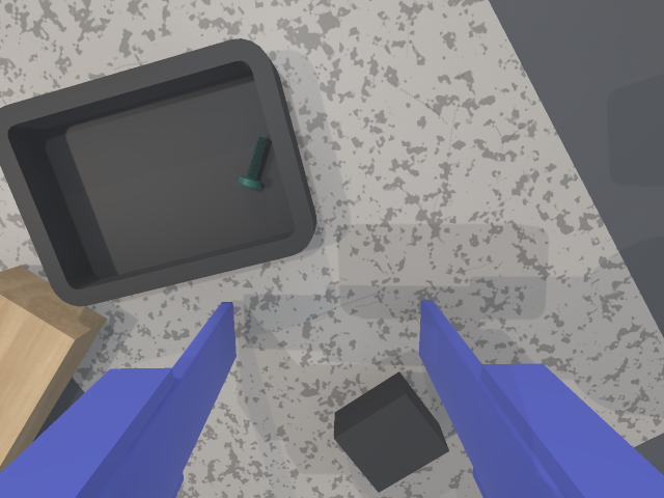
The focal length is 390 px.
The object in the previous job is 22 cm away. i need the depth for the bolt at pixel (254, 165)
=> 13.6 cm
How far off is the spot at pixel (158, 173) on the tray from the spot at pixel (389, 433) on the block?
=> 13 cm
